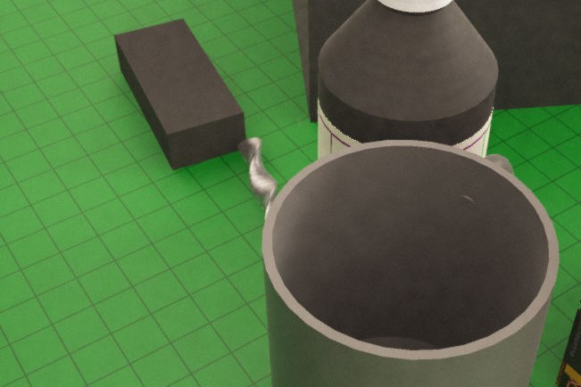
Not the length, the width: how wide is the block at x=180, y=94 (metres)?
0.043 metres
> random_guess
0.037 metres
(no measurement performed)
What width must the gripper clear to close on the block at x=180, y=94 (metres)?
0.043 metres
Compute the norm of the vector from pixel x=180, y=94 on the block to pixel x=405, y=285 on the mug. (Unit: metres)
0.172 metres
